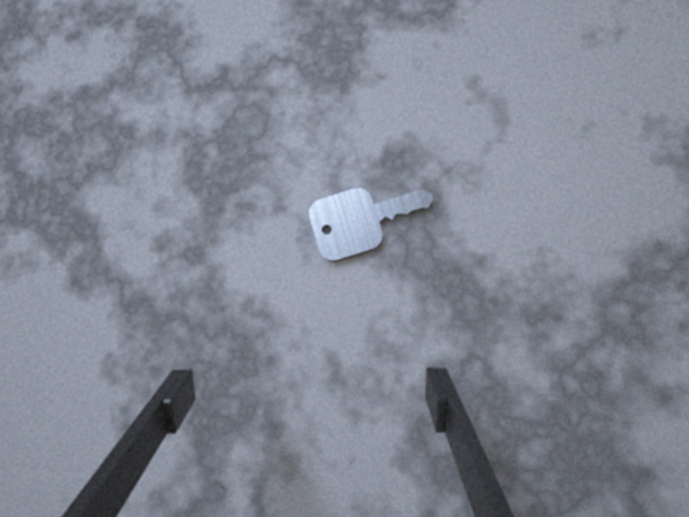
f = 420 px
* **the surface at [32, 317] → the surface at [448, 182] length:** 177 mm
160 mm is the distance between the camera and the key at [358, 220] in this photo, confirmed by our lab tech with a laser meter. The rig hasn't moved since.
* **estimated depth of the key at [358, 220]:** 160 mm
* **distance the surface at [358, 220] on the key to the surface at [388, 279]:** 25 mm
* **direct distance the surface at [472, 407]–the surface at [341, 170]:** 101 mm
